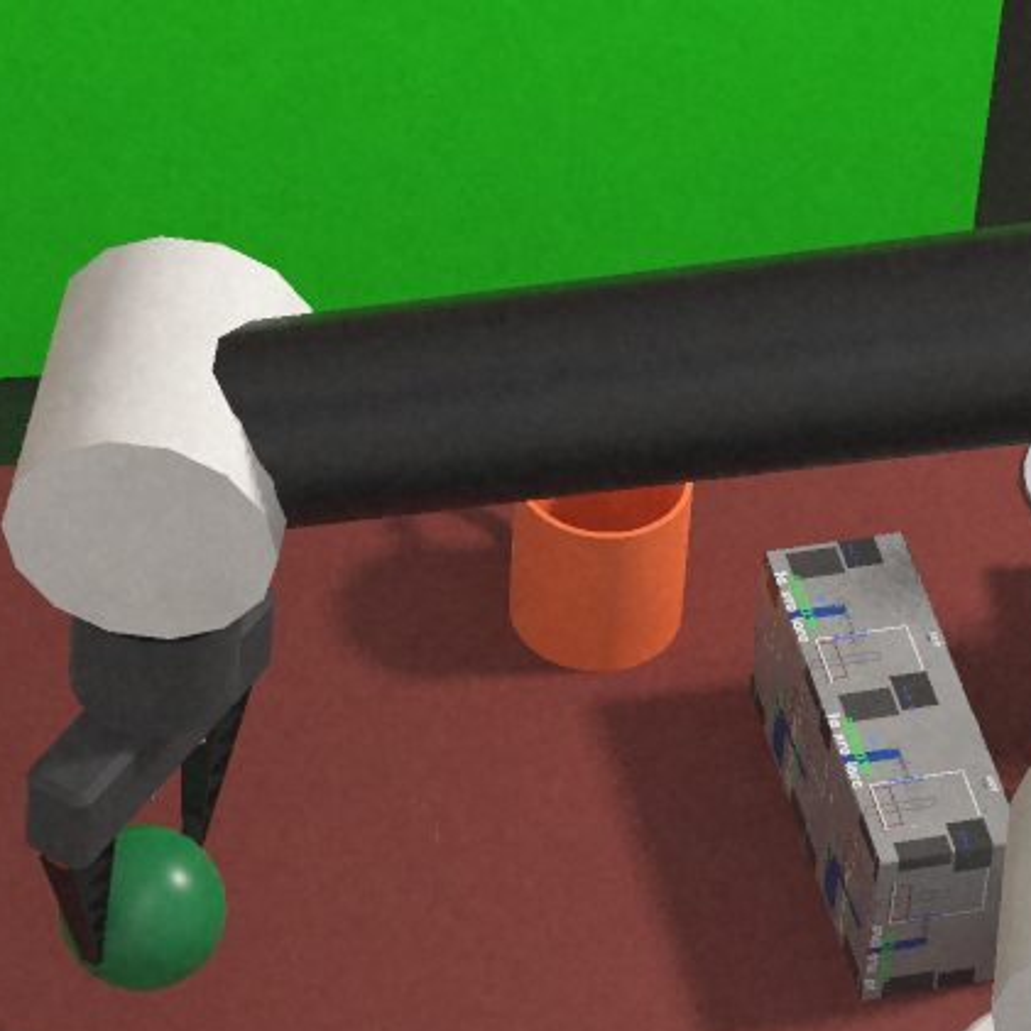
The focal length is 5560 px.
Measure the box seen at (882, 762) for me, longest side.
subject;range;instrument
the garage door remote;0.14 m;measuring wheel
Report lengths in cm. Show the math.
Depth ~ 234.9 cm
Edges: (807, 547), (963, 983)
Apparent size = sqrt((963 - 807)**2 + (983 - 547)**2) = 463 px
Real size = depth * apparent size / focal length = 234.9 * 463 / 5560 = 19.6 cm
